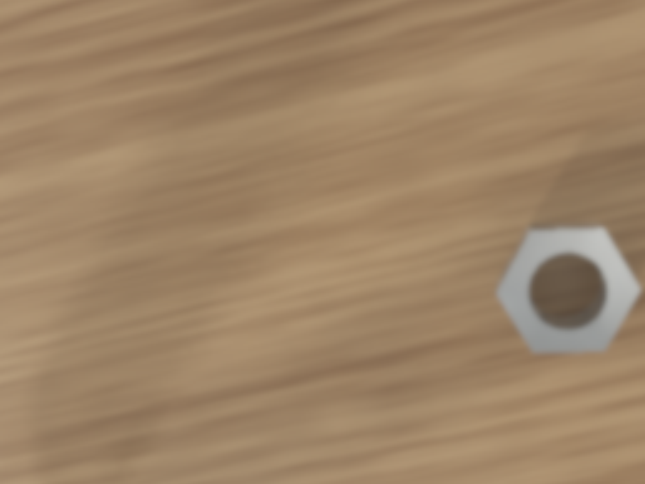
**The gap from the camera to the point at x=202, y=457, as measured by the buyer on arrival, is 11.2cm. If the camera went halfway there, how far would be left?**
5.6cm.

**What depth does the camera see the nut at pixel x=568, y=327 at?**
9.7cm.

